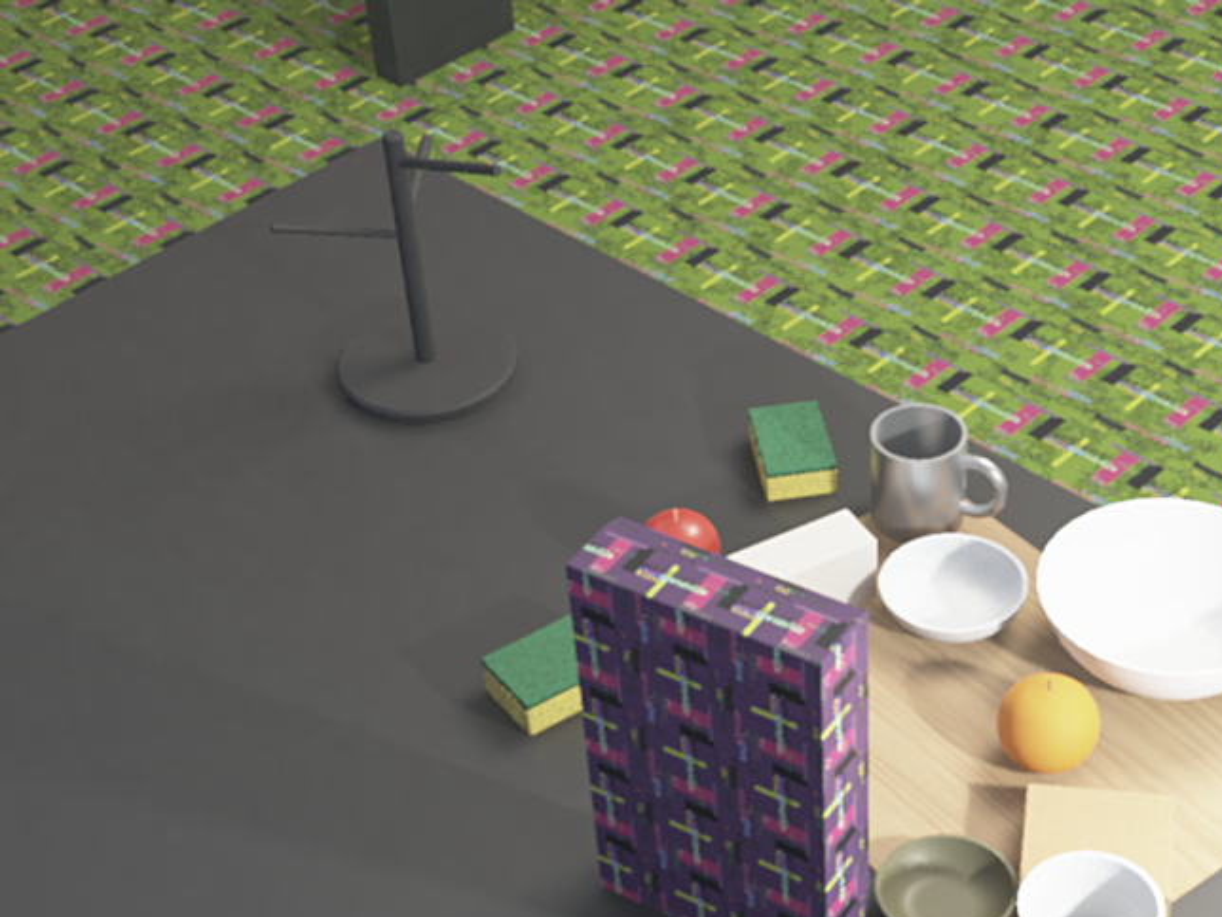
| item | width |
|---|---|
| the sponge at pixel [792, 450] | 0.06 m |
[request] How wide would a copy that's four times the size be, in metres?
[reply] That comes to 0.24 m.
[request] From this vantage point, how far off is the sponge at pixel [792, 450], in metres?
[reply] The camera is 1.92 m from the sponge at pixel [792, 450].
